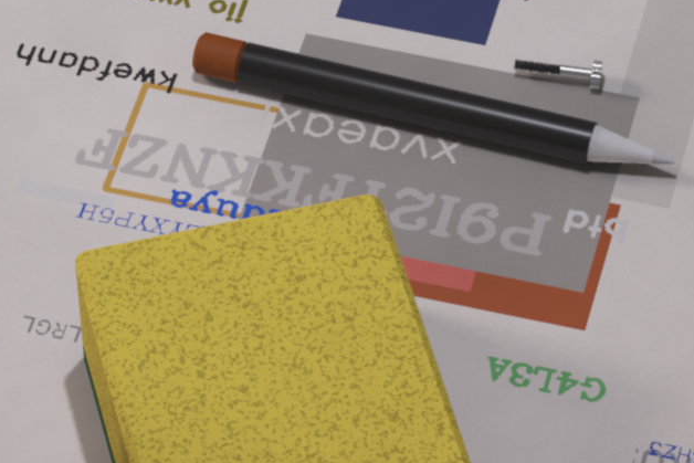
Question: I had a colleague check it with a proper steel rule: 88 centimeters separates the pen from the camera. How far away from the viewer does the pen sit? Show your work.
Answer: Depth = 88.0 cm (your figure)
There's nothing to calculate: the depth is 88.0 cm.
